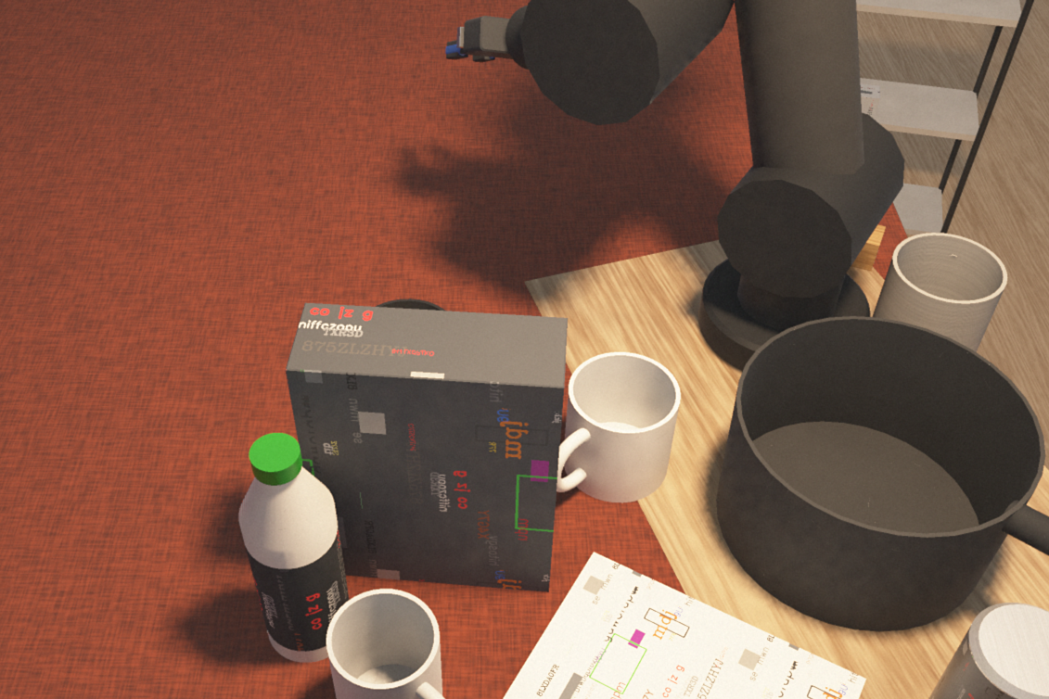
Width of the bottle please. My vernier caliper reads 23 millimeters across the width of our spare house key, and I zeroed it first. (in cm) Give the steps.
Depth ≈ 70.1 cm
Edge pixels: (249, 558), (339, 536)
Apparent size = √((339 - 249)² + (558 - 536)²) = 93 px
Focal length ≈ 1120 px
True size = depth · apparent size / focal length = 70.1 · 93 / 1120 = 5.8 cm
